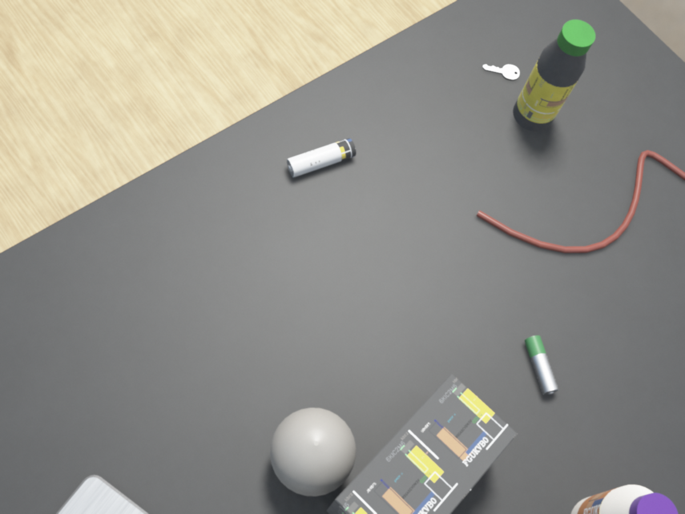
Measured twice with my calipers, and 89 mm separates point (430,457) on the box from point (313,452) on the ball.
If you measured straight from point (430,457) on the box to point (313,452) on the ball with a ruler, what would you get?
89 mm
